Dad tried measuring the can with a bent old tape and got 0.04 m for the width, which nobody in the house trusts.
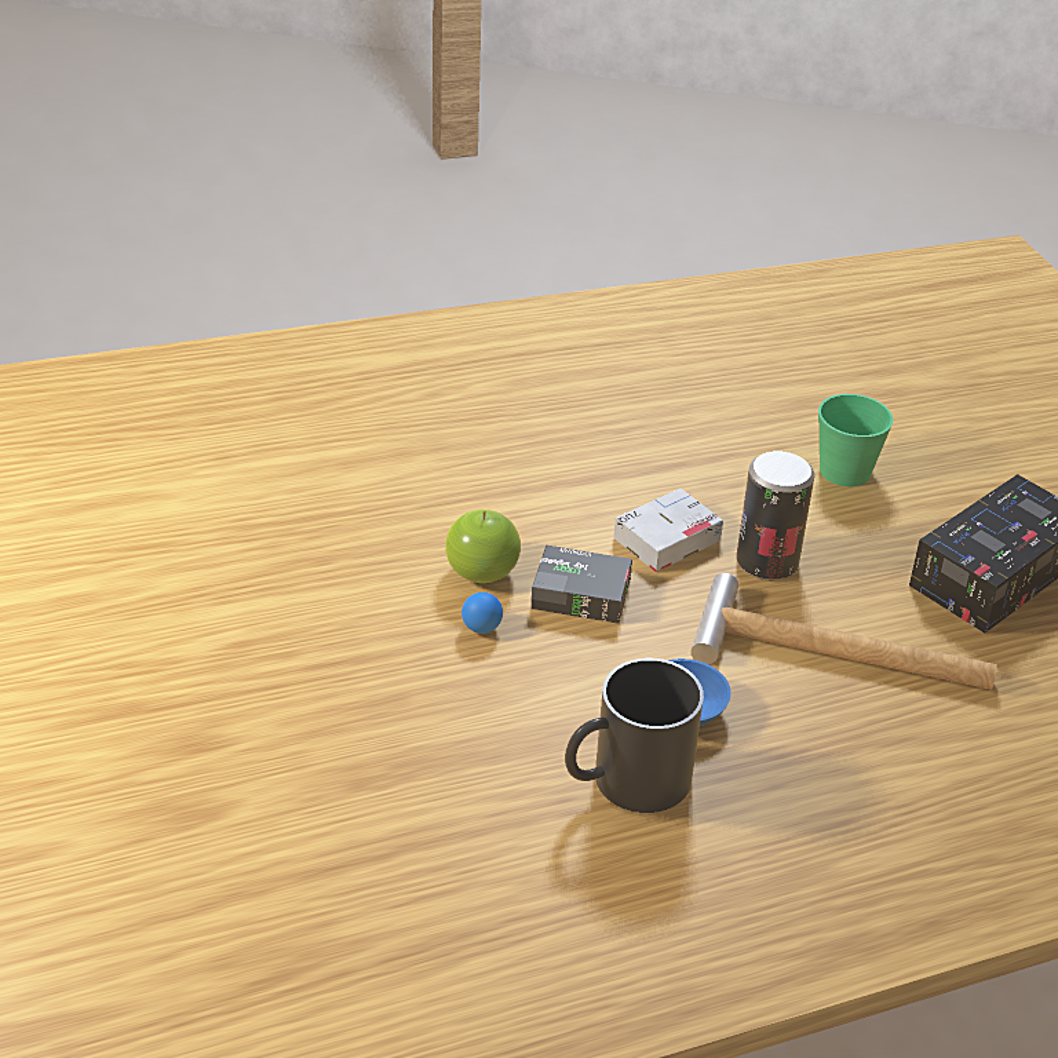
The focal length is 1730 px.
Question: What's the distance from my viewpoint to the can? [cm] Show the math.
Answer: True span ≈ 6.5 cm
Edges: (742, 511), (806, 520)
Span in pixels = √((806 − 742)² + (520 − 511)²) = 65 px
Depth = focal length × true span / span in pixels = 1730 × 6.5 / 65 = 173.0 cm
